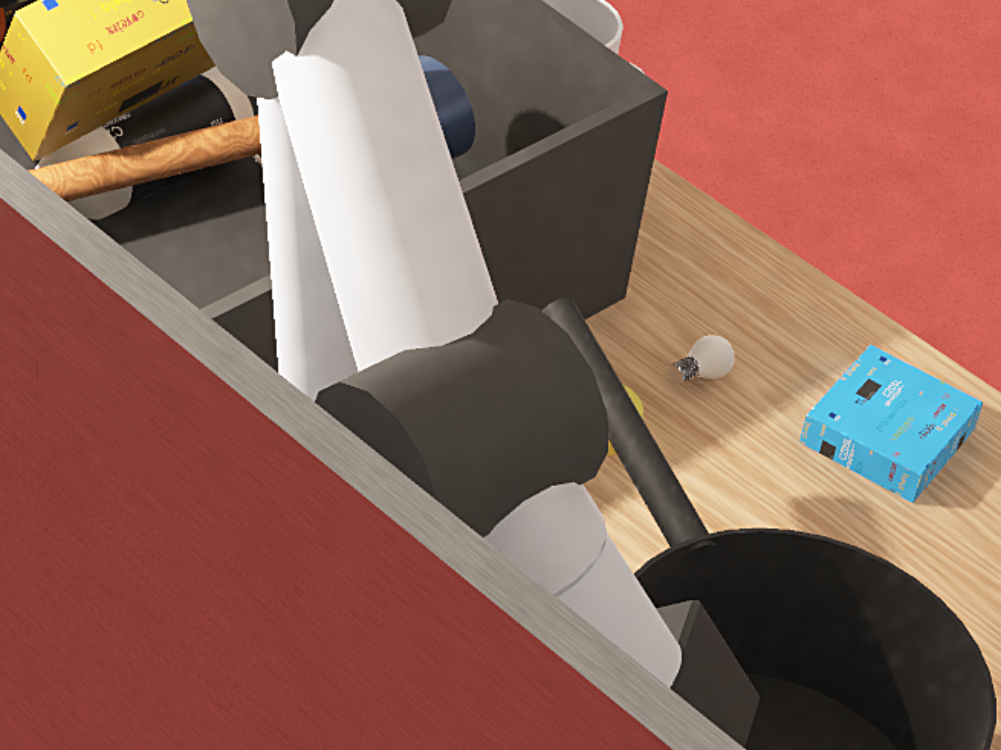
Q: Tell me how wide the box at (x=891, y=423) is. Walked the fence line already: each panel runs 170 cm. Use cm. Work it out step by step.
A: Depth ~ 177.8 cm
Opposite edges: (830, 389), (951, 454)
Span in pixels = sqrt((951 - 830)**2 + (454 - 389)**2) = 137 px
Focal length ~ 2940 px
True span = depth * span in pixels / focal length = 177.8 * 137 / 2940 = 8.3 cm
